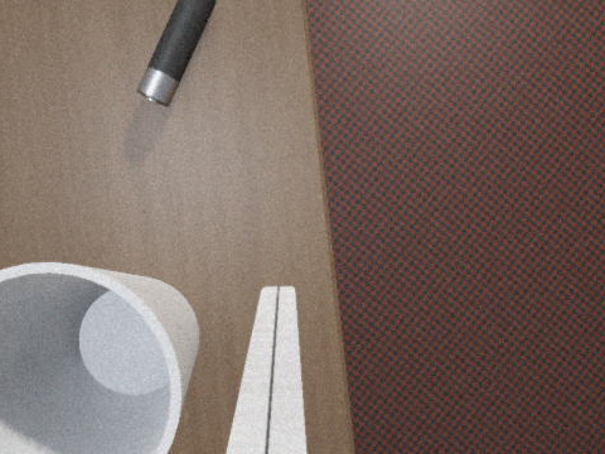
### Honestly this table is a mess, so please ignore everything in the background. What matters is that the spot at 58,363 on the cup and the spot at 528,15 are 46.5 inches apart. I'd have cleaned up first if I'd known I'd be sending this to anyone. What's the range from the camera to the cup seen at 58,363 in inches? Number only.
8.1

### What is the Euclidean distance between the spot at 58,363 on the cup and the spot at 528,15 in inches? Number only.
46.5

